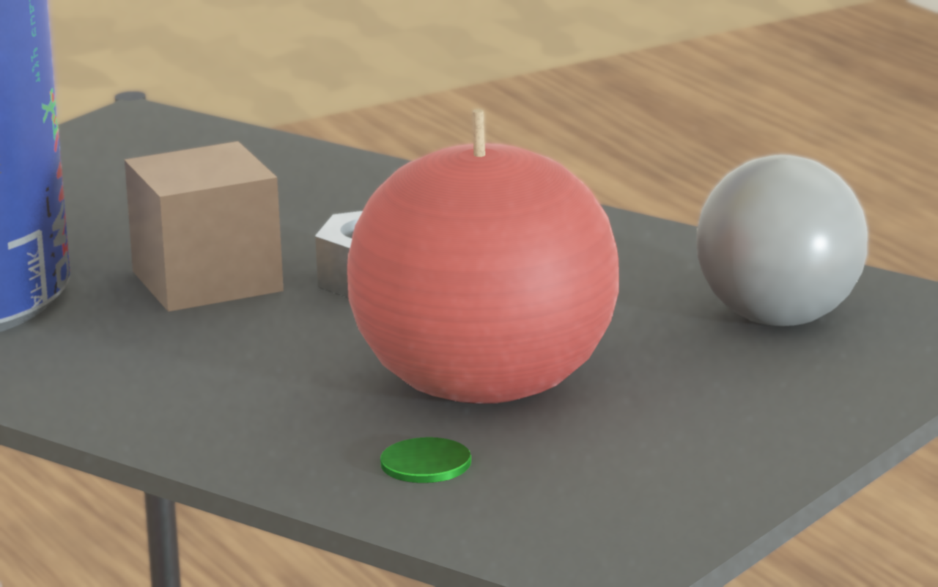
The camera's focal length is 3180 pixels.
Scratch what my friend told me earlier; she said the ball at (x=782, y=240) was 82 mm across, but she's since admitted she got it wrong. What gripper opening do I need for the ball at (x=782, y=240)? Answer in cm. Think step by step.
Depth ≈ 73.2 cm
Opposite edges: (696, 240), (867, 240)
Size in pixels = 867 - 696 = 171 px
Physical size = depth × size in pixels / focal length = 73.2 × 171 / 3180 = 3.9 cm
